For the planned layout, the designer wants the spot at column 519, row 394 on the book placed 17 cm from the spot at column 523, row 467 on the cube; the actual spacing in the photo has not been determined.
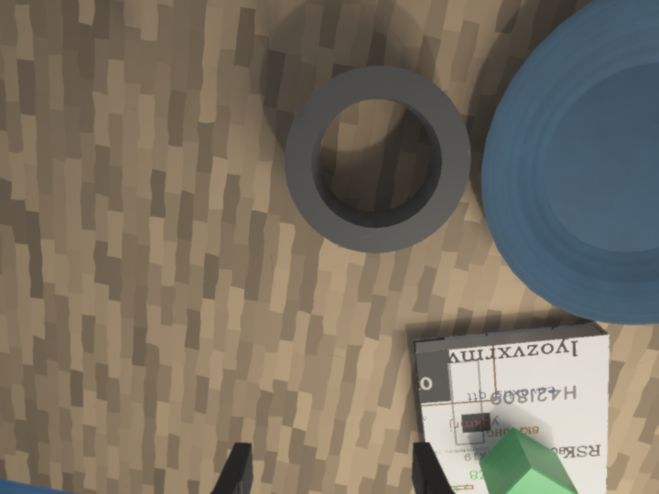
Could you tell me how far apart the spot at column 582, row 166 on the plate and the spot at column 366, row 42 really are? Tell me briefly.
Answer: Just about 16 cm.
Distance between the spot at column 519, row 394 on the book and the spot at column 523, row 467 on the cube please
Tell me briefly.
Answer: Just about 5 cm.
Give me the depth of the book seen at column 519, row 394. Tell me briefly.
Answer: About 33 cm from the camera.
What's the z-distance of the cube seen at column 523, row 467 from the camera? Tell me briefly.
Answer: Its depth is about 30 cm.
